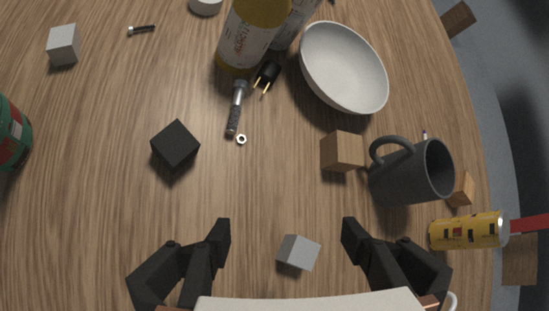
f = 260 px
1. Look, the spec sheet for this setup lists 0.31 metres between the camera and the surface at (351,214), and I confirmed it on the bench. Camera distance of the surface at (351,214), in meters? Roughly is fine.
That's 0.31 metres.
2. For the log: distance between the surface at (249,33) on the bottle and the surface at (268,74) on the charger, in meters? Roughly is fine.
I get 0.07 metres.
